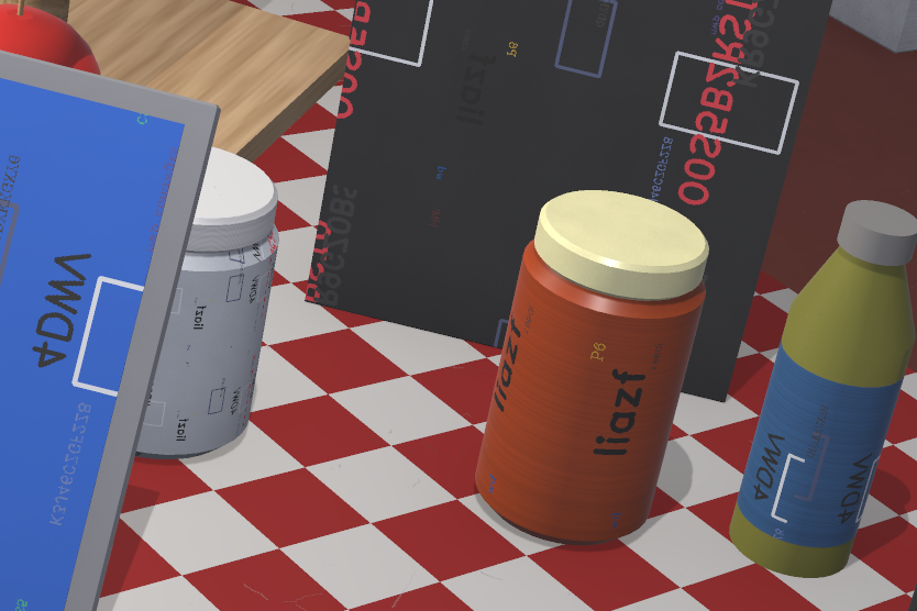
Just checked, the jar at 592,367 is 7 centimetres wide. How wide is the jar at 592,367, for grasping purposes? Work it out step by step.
Real size = 7.0 cm (as stated)
So the width is 7.0 cm.
